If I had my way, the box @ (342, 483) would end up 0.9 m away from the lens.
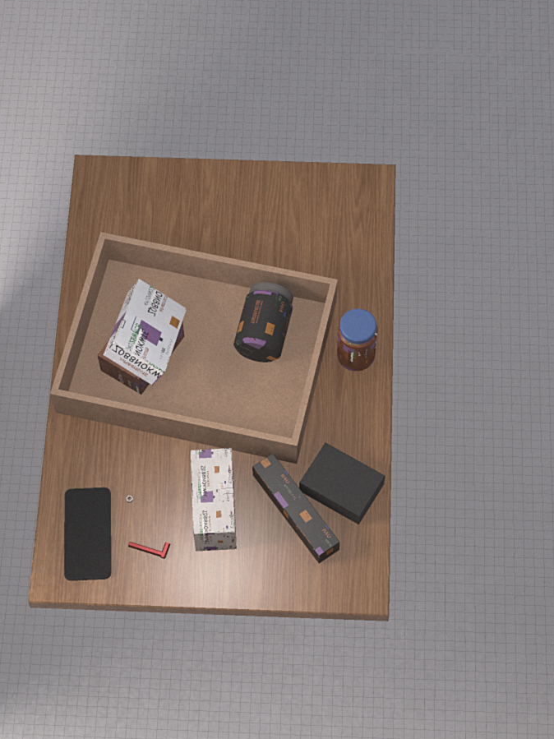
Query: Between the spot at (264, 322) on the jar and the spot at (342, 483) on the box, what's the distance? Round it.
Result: The distance is about 0.3 m.
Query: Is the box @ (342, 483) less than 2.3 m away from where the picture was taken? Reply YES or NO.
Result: NO
